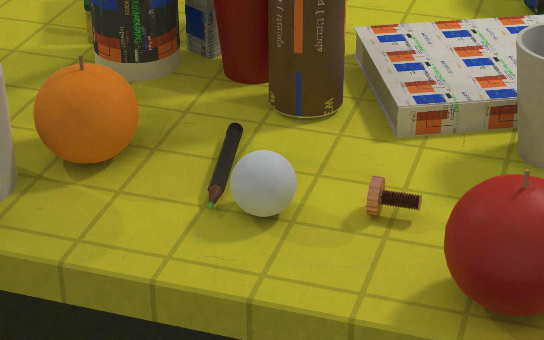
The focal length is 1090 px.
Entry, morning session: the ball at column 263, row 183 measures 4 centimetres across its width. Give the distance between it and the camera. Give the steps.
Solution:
Physical span = 4.0 cm (as stated)
Edges: (230, 183), (296, 183)
Span in the image = 296 - 230 = 66 px
Distance from the camera = focal length · physical span / span in the image = 1090 · 4.0 / 66 = 66.1 cm
